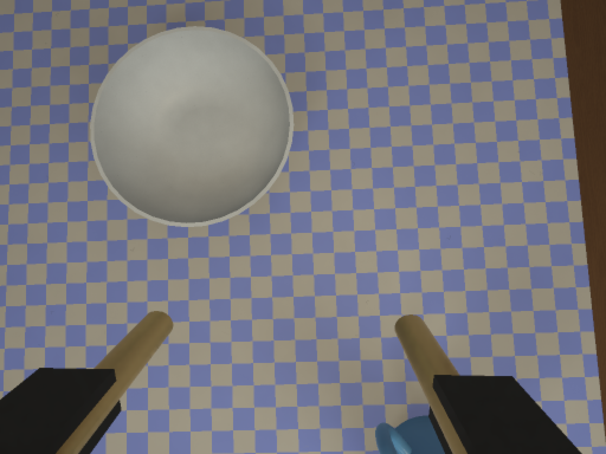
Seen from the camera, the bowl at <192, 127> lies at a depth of 26.3 cm.
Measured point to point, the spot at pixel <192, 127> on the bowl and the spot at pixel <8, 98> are 17.4 cm apart.
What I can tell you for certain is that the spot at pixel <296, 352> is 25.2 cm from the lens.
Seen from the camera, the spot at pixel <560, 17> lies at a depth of 26.4 cm.
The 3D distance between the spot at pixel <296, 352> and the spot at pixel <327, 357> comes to 2.6 cm.
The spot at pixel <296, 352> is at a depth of 25.2 cm.
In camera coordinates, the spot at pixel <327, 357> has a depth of 25.1 cm.
